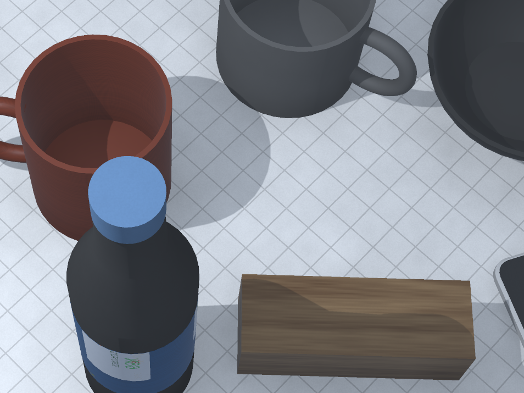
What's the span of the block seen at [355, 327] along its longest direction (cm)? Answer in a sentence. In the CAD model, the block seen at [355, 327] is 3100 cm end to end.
It looks closer to 12.4 cm, so I'd double-check that 3100 cm.
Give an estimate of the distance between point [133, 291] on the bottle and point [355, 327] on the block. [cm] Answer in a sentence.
They're about 17.2 cm apart.
